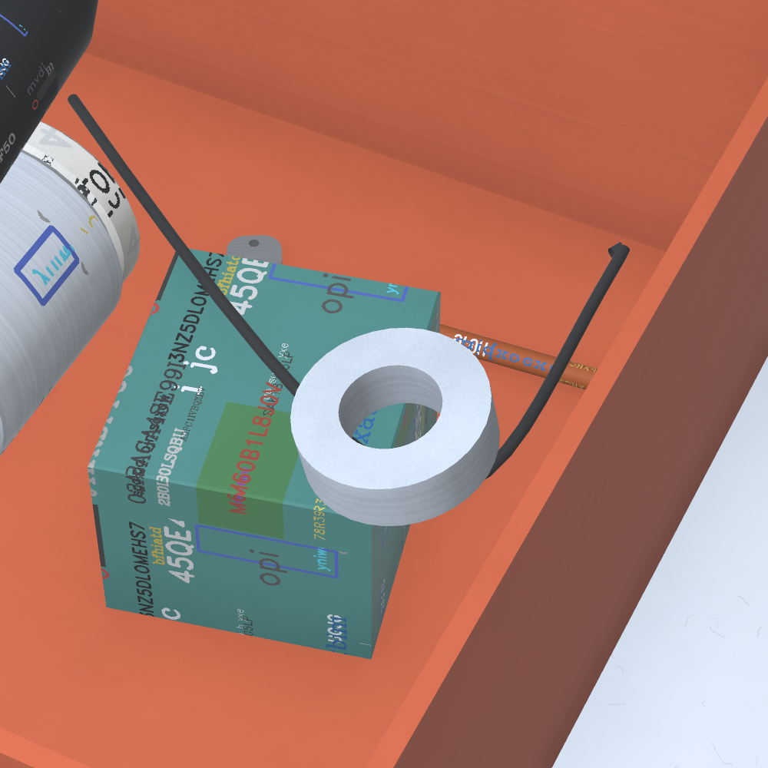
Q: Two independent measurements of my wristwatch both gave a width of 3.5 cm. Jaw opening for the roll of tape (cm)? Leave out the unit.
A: 6
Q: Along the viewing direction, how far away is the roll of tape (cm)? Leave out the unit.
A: 73
